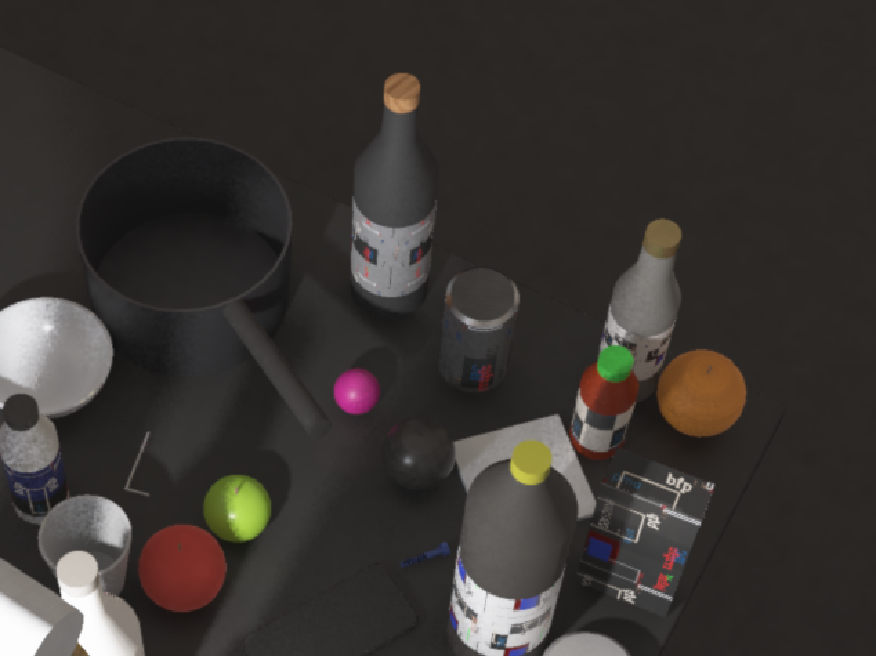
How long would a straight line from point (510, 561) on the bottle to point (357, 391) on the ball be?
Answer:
0.34 m
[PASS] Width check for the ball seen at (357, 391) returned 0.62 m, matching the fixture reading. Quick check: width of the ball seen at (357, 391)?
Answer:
I think there's been a mix-up: it looks like 0.04 m, not 0.62 m.
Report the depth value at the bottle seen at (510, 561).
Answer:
1.54 m
